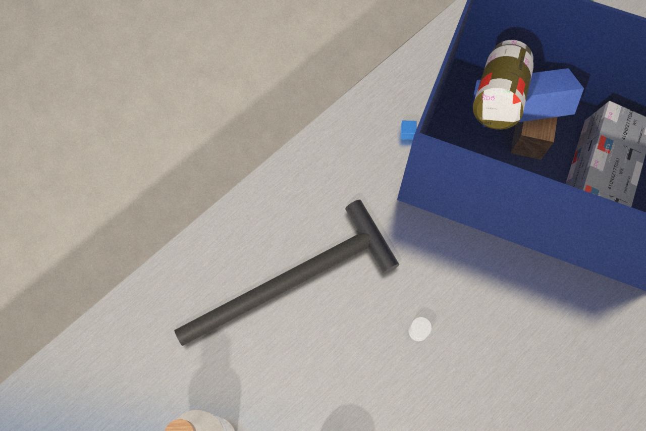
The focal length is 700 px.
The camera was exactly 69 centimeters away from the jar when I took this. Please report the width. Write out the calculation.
Distance from the camera = 69.0 cm (from the question)
Endpoints: (481, 77), (527, 91)
Span in the image = sqrt((527 - 481)**2 + (91 - 77)**2) = 48 px
True span = distance from the camera * span in the image / focal length = 69.0 * 48 / 700 = 4.7 cm
